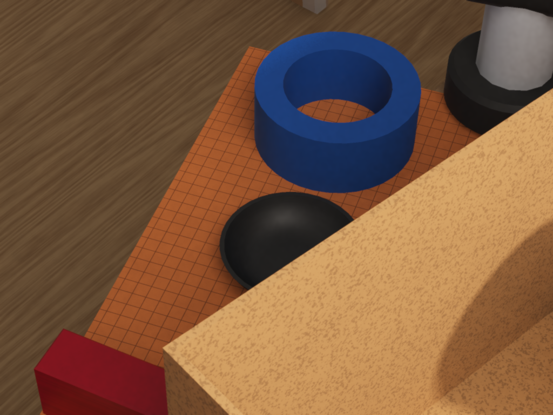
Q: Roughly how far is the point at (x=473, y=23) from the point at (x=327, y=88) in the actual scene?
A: 1456mm.
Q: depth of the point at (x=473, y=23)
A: 2333mm.
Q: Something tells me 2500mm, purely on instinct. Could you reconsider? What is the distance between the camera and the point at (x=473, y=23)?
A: 2333mm.
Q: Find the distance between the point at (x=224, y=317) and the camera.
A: 529mm.
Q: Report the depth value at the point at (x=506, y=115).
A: 894mm.
